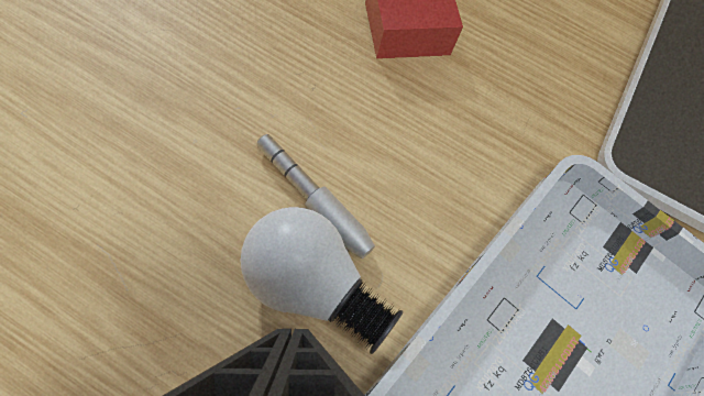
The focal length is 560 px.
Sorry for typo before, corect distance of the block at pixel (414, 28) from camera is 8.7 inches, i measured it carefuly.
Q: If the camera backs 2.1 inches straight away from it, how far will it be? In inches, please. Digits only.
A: 10.8
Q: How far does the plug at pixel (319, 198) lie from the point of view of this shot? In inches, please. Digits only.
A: 7.7
